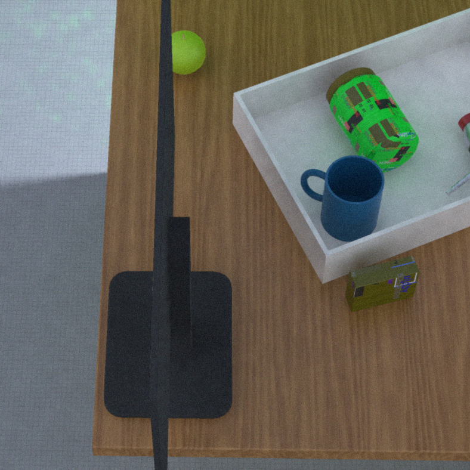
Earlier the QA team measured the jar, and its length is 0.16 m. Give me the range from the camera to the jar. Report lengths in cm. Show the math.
Real size: about 16.0 cm, as given
Edge pixels: (342, 74), (400, 165)
Size in pixels = sqrt((400 - 342)^2 + (165 - 74)^2) = 108 px
Focal length: about 1420 px
Depth = focal length * real size / size in pixels = 1420 * 16.0 / 108 = 210.4 cm
